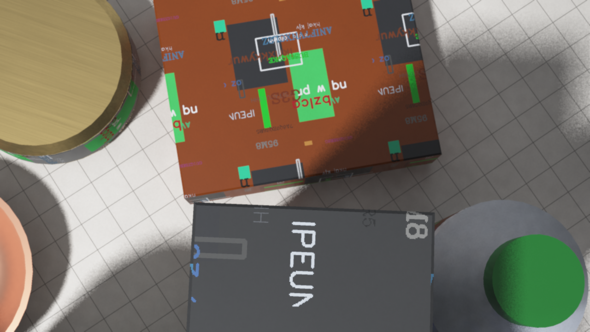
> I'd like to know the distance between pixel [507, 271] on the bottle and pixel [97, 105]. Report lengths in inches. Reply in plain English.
The distance from pixel [507, 271] on the bottle to pixel [97, 105] is 8 inches.
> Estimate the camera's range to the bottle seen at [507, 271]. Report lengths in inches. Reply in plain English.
The bottle seen at [507, 271] sits 11.5 inches from the camera.
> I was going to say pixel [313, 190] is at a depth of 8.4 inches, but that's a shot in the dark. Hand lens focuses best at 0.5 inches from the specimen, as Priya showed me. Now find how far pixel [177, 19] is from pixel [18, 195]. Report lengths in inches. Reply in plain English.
As the crow flies, pixel [18, 195] to pixel [177, 19] is 4.5 inches.
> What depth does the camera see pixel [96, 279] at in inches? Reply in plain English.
The distance from the camera to pixel [96, 279] is 16.9 inches.
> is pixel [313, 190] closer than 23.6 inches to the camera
yep
